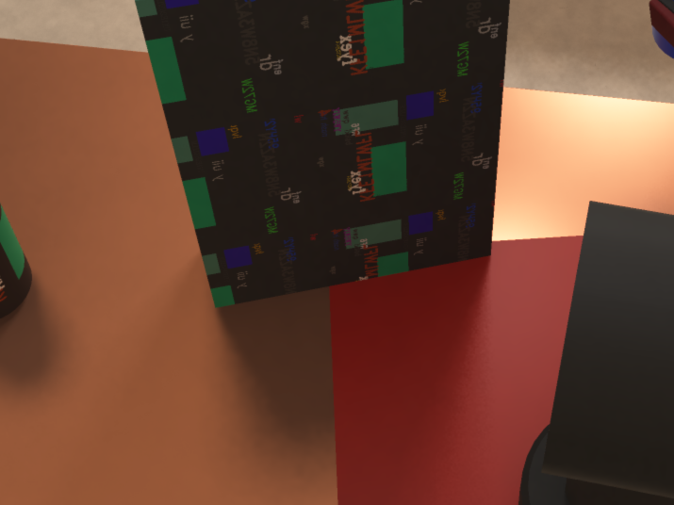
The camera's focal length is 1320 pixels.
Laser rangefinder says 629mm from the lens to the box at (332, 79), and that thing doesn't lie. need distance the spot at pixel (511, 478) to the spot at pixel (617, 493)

111mm

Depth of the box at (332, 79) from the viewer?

629mm

